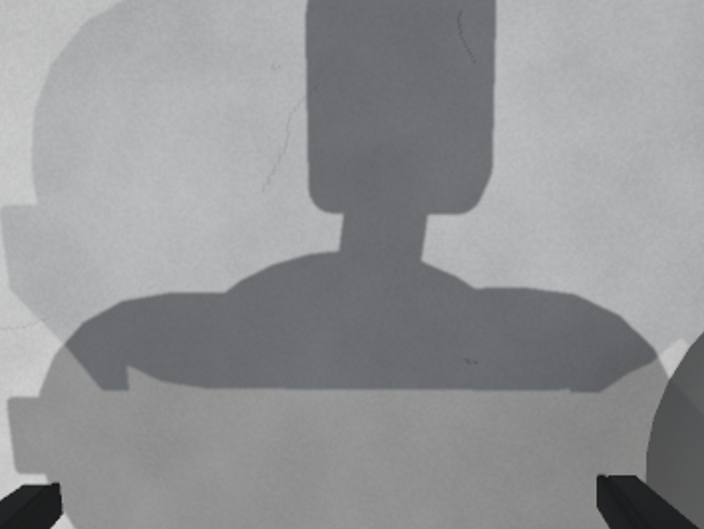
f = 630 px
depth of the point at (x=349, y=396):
14 cm
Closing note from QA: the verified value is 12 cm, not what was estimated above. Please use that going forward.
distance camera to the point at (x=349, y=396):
12 cm
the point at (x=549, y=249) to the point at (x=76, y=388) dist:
9.3 cm
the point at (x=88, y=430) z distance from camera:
12.5 cm
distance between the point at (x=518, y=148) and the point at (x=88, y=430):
9.7 cm
